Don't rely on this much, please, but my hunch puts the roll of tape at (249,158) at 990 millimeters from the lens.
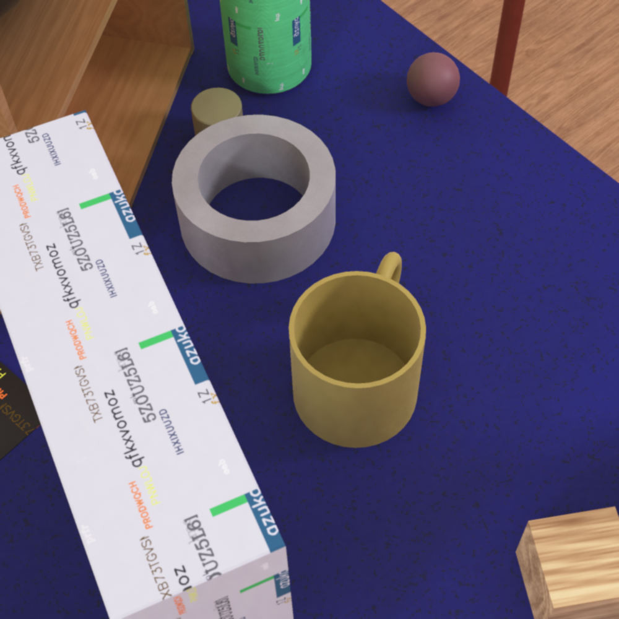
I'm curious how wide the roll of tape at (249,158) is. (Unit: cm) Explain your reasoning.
Distance ≈ 72.1 cm
Edges: (174, 199), (335, 199)
Span in pixels = 335 - 174 = 161 px
Focal length ≈ 1080 px
Physical span = distance * span in pixels / focal length = 72.1 * 161 / 1080 = 10.7 cm
